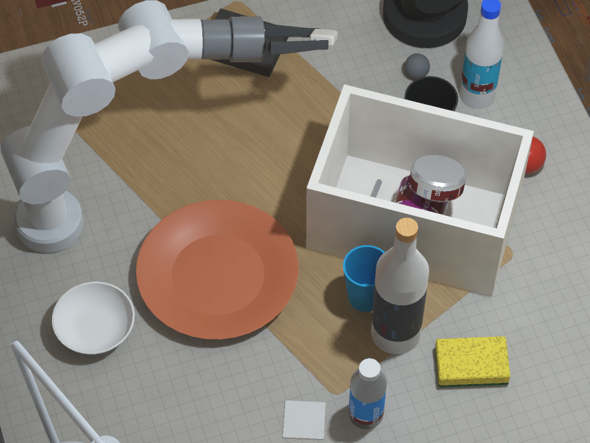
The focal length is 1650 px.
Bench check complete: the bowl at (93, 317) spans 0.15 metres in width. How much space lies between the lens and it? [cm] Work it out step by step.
True size: about 15.0 cm (your figure)
Edge pixels: (52, 318), (134, 318)
Size in the image = 134 - 52 = 82 px
Depth = focal length * true size / size in the image = 1650 * 15.0 / 82 = 301.8 cm
